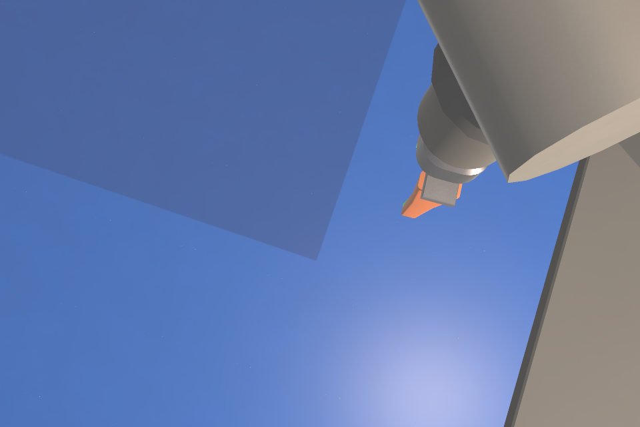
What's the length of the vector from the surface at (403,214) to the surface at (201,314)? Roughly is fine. 78 centimetres
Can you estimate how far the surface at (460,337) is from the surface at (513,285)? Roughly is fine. 12 centimetres
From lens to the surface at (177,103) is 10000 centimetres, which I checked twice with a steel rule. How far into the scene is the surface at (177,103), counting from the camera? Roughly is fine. It looks closer to 139 centimetres, so I'd double-check that 10000 centimetres.
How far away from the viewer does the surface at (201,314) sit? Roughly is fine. 132 centimetres
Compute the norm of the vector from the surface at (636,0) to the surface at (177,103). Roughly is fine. 116 centimetres
